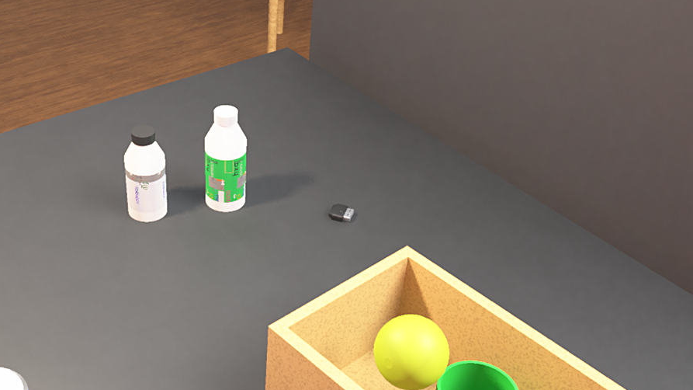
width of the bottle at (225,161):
2 in
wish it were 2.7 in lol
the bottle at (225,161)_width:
2 in
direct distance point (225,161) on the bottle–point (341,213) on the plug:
6.8 in
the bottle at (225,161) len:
5.7 in
